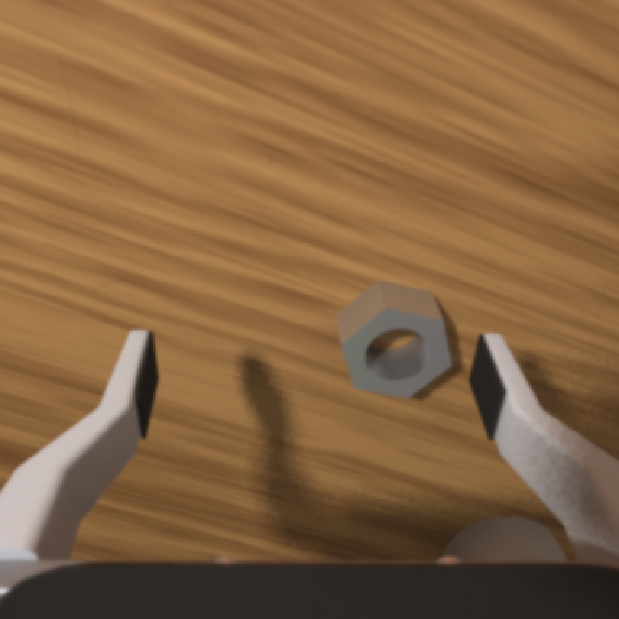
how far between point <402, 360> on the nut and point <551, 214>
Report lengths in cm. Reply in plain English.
Going straight from point <402, 360> on the nut to point <551, 214> covers 6.5 cm.

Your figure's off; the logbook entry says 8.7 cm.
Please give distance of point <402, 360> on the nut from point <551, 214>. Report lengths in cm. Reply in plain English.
The Euclidean distance from point <402, 360> on the nut to point <551, 214> measures 8.7 cm.

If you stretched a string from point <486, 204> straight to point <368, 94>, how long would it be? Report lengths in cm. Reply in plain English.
The Euclidean distance from point <486, 204> to point <368, 94> measures 6.7 cm.

